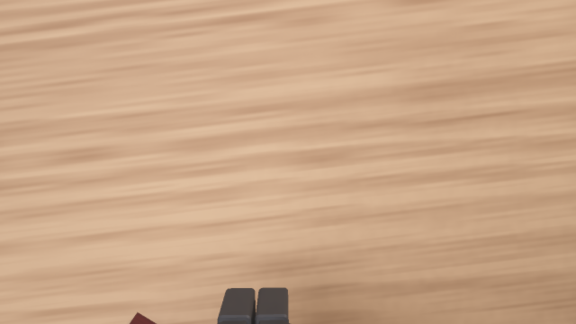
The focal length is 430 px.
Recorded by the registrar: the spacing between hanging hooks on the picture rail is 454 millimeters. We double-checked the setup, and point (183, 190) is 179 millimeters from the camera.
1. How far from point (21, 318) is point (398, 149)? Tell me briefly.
It comes to 174 millimeters.
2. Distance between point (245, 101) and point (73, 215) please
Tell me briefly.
I get 86 millimeters.
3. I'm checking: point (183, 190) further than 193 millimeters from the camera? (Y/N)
N.
